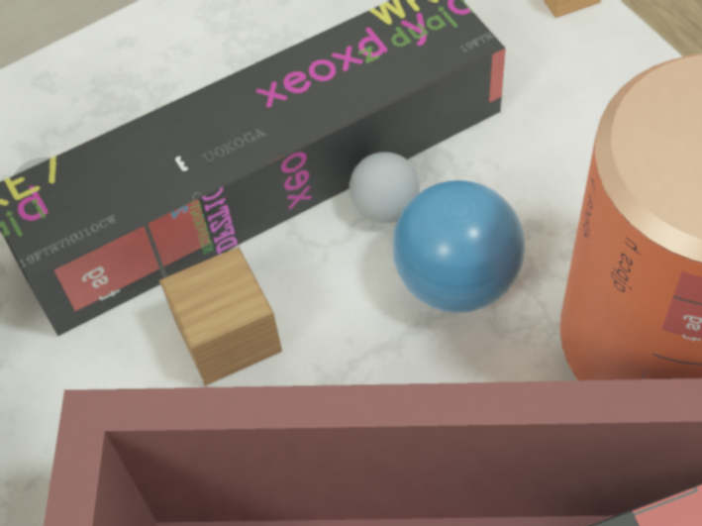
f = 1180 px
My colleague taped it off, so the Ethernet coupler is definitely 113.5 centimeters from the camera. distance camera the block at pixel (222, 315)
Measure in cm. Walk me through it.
True size: about 3.1 cm
Opposite edges: (180, 334), (265, 296)
Apparent size = sqrt((265 - 180)^2 + (334 - 296)^2) = 93 px
Distance = focal length * true size / apparent size = 1180 * 3.1 / 93 = 39.3 cm
